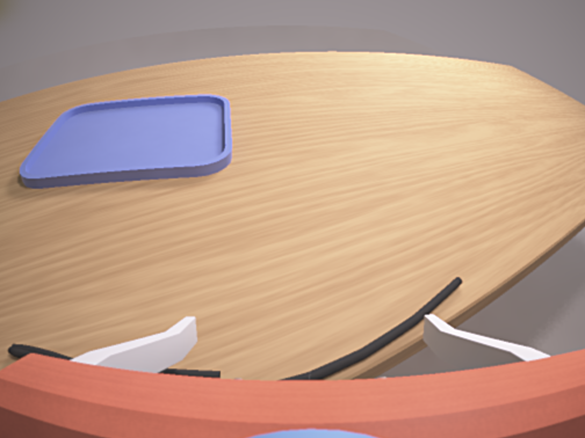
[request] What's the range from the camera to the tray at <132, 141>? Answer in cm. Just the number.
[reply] 37.7
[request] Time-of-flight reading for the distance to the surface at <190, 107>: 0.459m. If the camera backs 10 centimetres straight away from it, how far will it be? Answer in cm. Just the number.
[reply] 55.9
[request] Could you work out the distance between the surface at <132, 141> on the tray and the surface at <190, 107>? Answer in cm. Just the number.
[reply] 11.2
